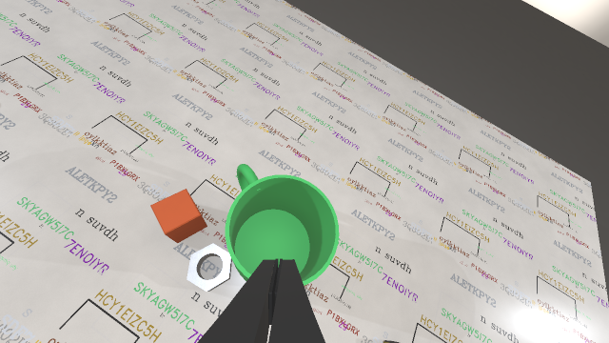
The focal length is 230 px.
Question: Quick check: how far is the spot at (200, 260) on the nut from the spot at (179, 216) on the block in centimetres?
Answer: Close to 5.1 cm.

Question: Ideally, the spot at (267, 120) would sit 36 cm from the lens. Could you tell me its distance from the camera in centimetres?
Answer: I'd say 34.8 cm.

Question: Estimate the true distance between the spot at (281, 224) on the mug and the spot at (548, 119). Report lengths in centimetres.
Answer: That's roughly 261.7 cm.

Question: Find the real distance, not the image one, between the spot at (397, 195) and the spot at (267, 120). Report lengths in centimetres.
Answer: Around 22.3 cm.

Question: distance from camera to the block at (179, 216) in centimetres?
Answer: I'd estimate 21.7 cm.

